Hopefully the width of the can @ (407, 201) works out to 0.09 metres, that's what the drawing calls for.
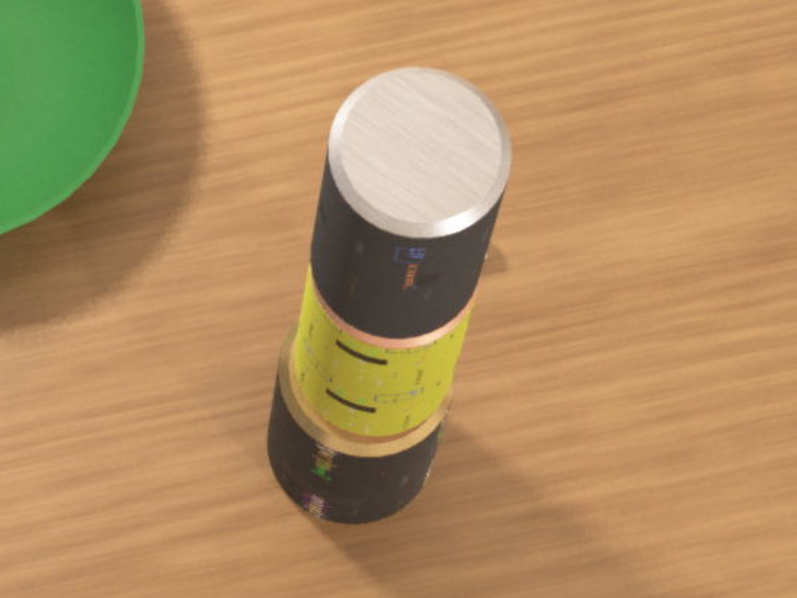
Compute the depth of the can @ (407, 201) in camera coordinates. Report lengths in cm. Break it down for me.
Physical size ≈ 6.4 cm
Edges: (321, 187), (495, 219)
Size in the image = √((495 - 321)² + (219 - 187)²) = 177 px
Focal length ≈ 3990 px
Distance = focal length × physical size / size in the image = 3990 × 6.4 / 177 = 144.3 cm
